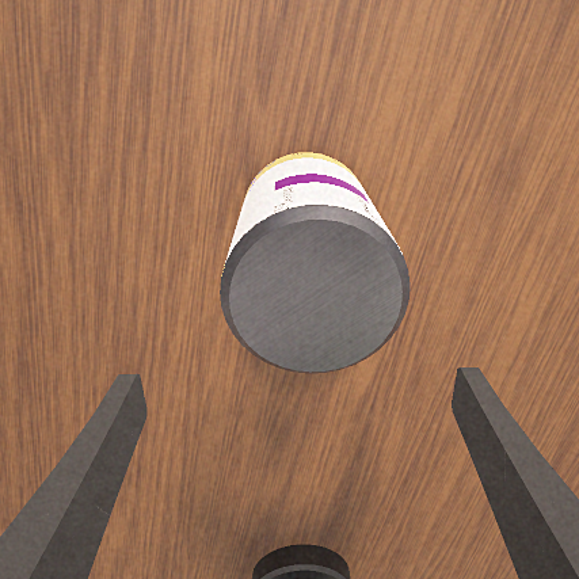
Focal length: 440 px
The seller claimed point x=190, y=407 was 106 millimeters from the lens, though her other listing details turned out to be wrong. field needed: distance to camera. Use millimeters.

337

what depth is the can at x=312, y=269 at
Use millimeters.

163

